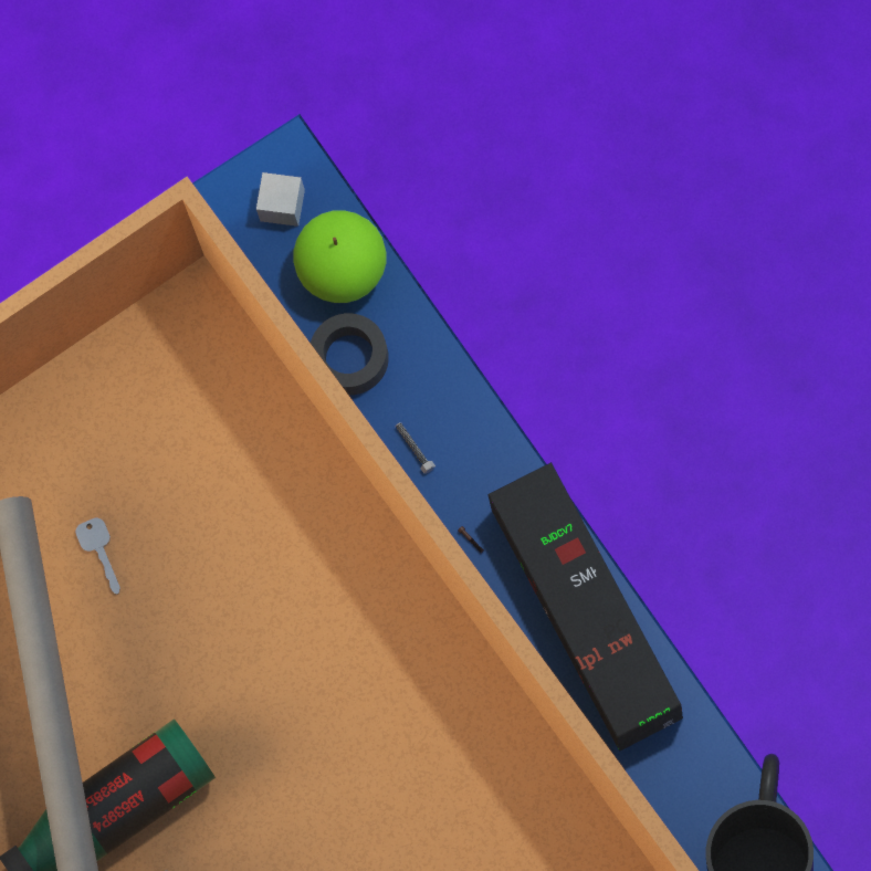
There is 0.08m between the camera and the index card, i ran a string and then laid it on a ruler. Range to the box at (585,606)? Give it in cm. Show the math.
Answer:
Physical size ~ 18.6 cm
Edge pixels: (518, 479), (653, 733)
Size in pixels = sqrt((653 - 518)**2 + (733 - 479)**2) = 288 px
Focal length ~ 4950 px
Depth = focal length * physical size / size in pixels = 4950 * 18.6 / 288 = 319.7 cm
